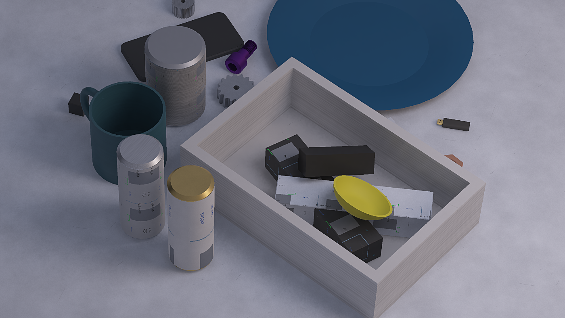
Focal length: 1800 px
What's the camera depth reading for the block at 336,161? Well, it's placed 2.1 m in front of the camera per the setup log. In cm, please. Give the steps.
Depth = 210.0 cm, as given
Answer: 210.0 cm
